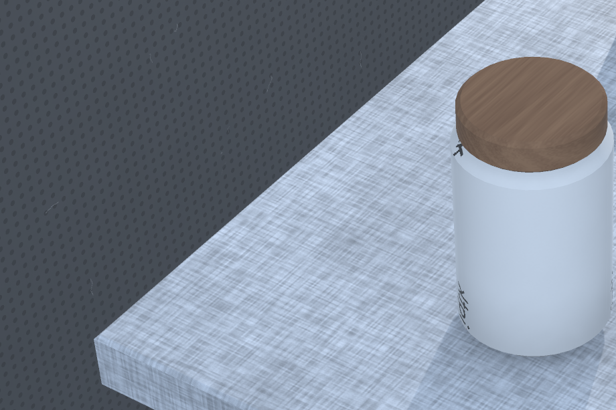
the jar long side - 12.2 cm.
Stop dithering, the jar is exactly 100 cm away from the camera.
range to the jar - 100 cm.
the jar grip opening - 6.9 cm.
